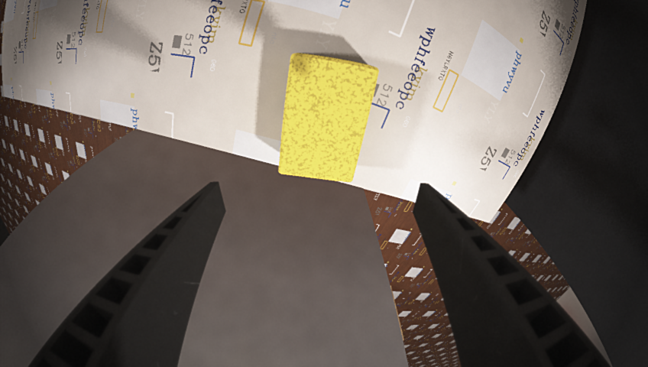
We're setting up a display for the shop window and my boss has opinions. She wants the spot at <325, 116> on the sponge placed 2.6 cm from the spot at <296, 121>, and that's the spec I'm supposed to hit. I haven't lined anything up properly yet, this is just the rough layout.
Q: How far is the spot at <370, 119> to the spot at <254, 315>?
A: 35.8 cm.
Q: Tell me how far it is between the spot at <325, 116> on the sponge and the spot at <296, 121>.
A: 2.1 cm.
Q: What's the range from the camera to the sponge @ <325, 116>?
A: 16.8 cm.
